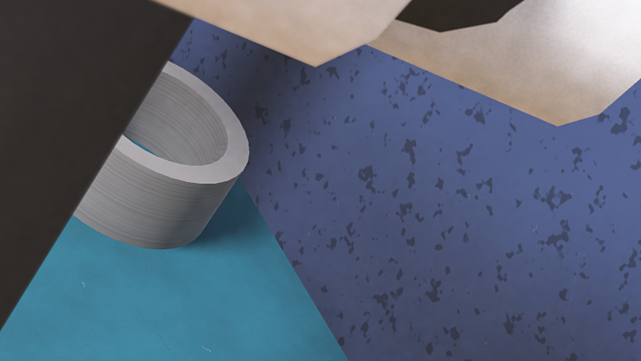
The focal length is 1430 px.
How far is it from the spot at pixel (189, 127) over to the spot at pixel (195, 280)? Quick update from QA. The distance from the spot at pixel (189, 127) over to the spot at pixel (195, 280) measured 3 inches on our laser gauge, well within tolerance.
It comes to 3 inches.
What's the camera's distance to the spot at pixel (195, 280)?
23.4 inches.
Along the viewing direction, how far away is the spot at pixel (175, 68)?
Depth: 24.9 inches.
